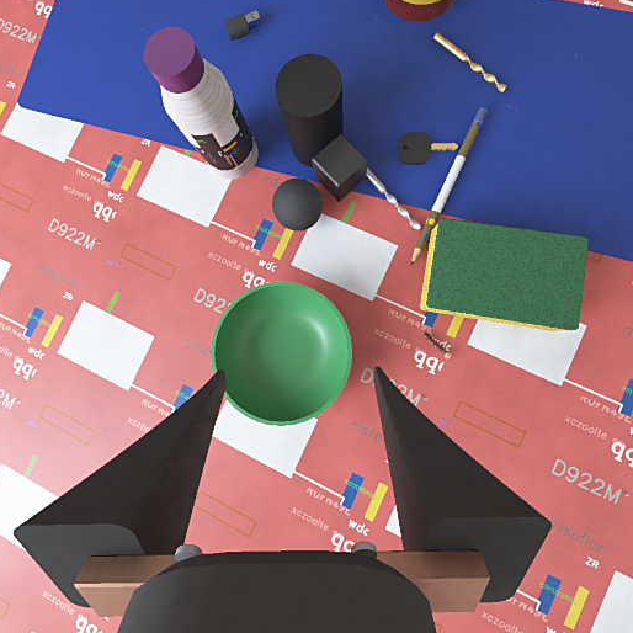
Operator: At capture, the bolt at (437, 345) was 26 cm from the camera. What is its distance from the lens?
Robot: 26 cm.
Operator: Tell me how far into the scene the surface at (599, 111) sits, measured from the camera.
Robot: 26.4 cm.
